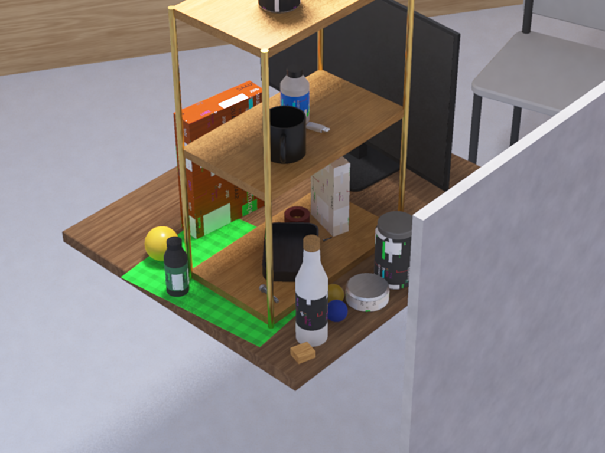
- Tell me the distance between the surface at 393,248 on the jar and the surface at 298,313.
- about 24 centimetres
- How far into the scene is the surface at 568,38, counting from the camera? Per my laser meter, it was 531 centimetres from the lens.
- 531 centimetres
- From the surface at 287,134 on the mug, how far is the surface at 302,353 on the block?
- about 41 centimetres
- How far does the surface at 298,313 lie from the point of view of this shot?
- about 251 centimetres
